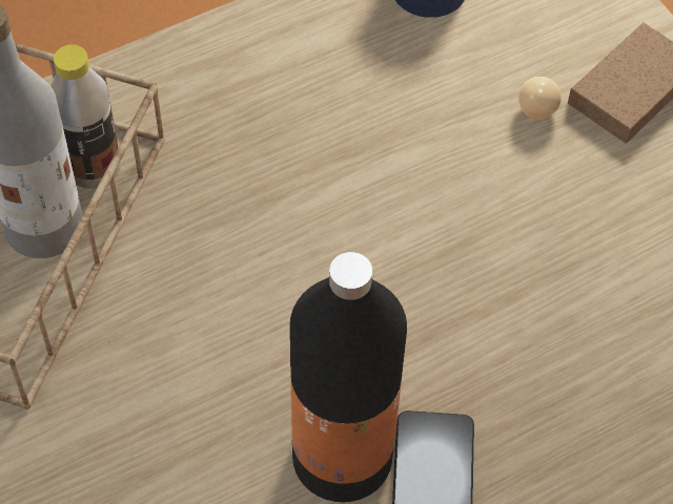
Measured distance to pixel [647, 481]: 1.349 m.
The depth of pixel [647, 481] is 1.349 m.
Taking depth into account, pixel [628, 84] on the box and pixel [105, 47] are 1.234 m apart.
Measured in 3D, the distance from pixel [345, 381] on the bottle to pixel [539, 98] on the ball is 0.506 m.
